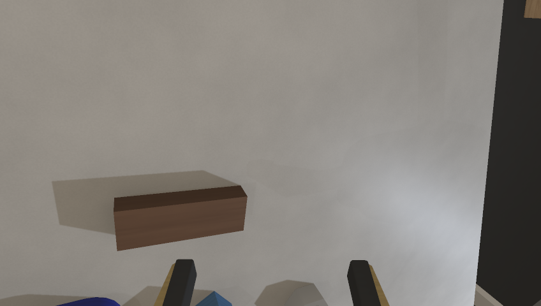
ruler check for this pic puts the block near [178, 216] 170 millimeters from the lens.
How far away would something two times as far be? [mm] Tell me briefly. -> It works out to 340 millimeters.
